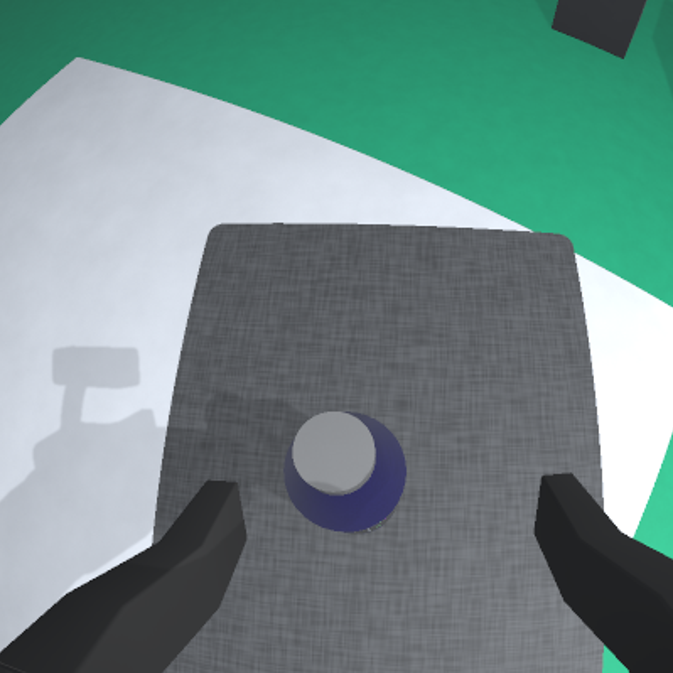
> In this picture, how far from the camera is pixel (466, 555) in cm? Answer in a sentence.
It's roughly 30.3 centimetres from the lens.
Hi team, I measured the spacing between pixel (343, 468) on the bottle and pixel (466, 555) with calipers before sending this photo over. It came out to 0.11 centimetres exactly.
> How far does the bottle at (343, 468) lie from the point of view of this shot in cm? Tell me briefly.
Roughly 17.1 centimetres from the viewpoint.
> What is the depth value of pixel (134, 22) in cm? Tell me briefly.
Estimated at 177.4 centimetres.
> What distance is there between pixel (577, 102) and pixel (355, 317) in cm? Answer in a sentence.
I get 142.9 centimetres.
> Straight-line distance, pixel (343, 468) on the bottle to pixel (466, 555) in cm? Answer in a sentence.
That 0.11 centimetres doesn't fit this picture. I'd estimate 18.7 centimetres.
